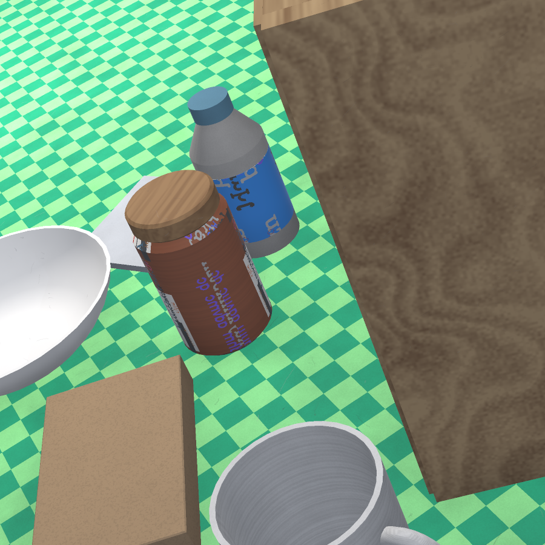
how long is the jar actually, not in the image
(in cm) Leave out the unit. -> 12.8
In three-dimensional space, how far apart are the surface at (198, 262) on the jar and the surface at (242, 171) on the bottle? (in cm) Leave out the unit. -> 10.9
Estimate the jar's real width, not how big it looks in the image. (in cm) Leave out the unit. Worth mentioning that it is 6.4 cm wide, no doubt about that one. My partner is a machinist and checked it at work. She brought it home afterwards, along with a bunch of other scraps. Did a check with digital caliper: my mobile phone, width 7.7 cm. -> 6.4
